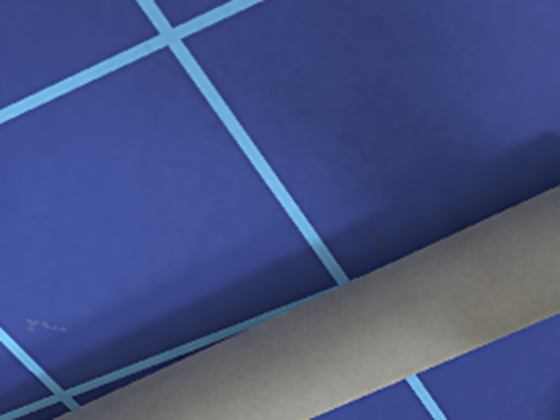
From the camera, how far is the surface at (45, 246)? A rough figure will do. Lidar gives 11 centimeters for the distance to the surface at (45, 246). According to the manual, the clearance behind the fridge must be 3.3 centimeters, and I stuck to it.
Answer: 11 centimeters
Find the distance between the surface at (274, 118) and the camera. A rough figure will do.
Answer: 10 centimeters
